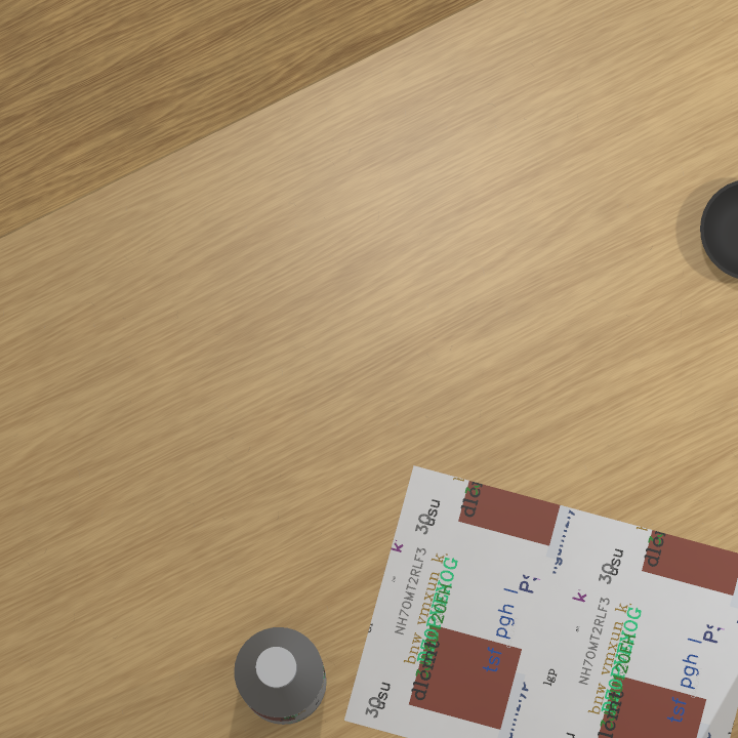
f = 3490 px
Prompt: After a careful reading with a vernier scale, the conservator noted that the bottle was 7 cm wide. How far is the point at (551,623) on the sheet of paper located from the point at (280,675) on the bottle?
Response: 29 cm.

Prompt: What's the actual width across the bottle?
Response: 7 cm.

